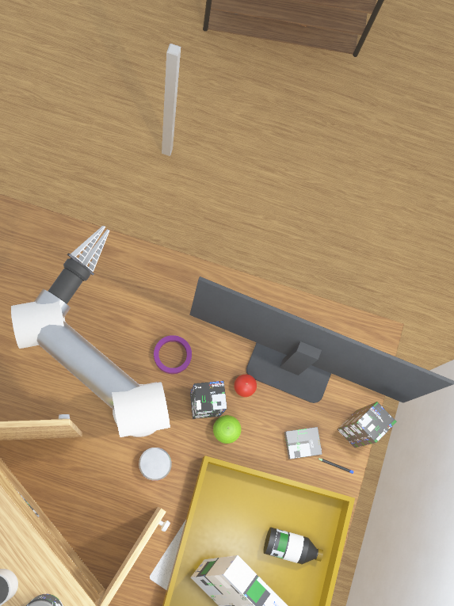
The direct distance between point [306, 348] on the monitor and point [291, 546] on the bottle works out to 0.51 m.
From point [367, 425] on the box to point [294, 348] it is 0.26 m.
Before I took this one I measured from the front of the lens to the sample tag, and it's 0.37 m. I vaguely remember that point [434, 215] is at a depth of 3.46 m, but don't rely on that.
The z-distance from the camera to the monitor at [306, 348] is 2.04 m.
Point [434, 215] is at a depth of 3.26 m.
